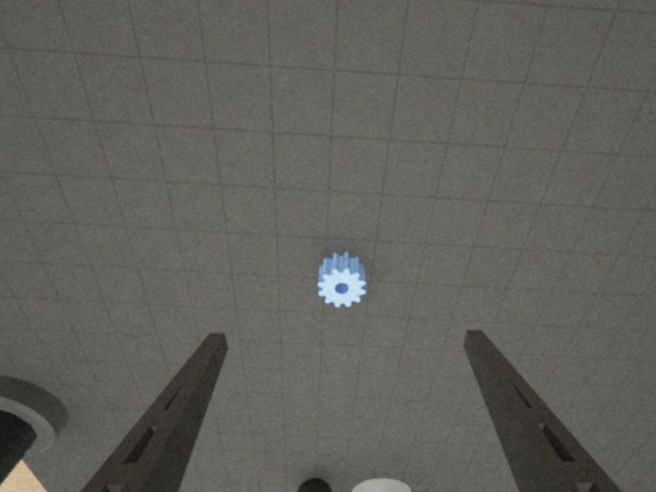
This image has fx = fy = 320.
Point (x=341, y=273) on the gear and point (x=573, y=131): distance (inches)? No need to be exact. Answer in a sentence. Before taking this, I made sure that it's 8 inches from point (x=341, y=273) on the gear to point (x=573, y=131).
Taking depth into account, point (x=341, y=273) on the gear and point (x=573, y=131) are 8 inches apart.
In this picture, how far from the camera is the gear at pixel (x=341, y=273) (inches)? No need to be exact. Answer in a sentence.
Relative to the camera, the gear at pixel (x=341, y=273) sits at a depth of 10 inches.
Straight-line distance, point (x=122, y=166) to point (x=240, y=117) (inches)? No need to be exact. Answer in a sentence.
The Euclidean distance from point (x=122, y=166) to point (x=240, y=117) measures 4 inches.
